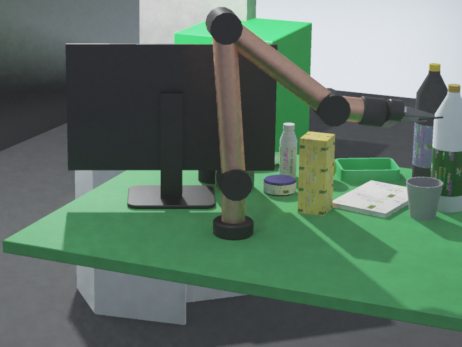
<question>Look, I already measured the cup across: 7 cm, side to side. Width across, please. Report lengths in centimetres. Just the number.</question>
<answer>7</answer>
